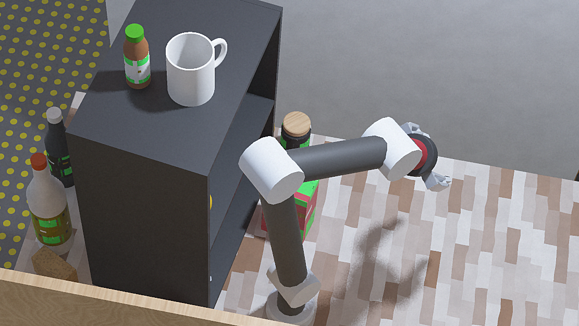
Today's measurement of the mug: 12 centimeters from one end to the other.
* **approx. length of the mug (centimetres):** 12
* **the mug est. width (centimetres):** 8
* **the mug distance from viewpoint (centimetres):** 200
